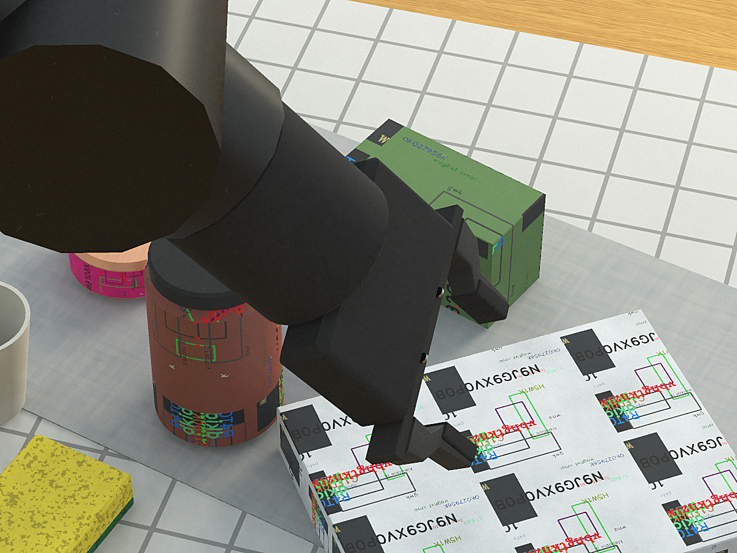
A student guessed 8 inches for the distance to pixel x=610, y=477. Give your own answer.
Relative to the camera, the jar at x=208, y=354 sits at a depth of 57.1 inches.
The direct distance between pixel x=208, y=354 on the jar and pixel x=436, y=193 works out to 8.7 inches.
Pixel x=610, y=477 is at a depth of 57 inches.
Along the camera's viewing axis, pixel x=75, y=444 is 59.8 inches out.
